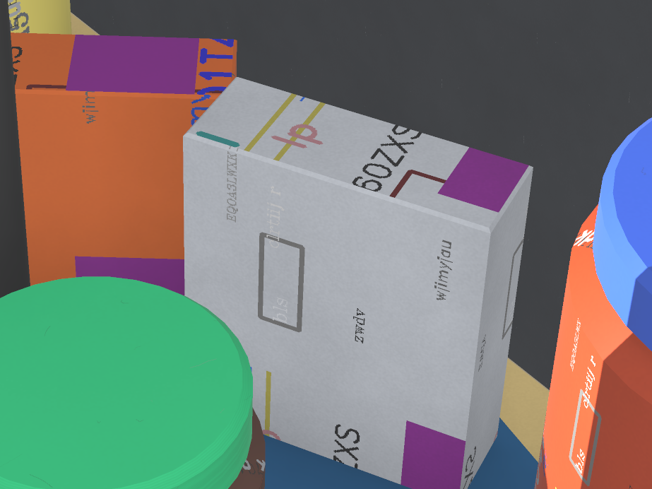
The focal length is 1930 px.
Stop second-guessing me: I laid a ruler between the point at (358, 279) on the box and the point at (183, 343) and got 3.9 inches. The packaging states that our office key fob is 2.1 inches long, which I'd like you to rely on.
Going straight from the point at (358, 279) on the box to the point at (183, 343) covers 3.9 inches.
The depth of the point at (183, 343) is 17.1 inches.
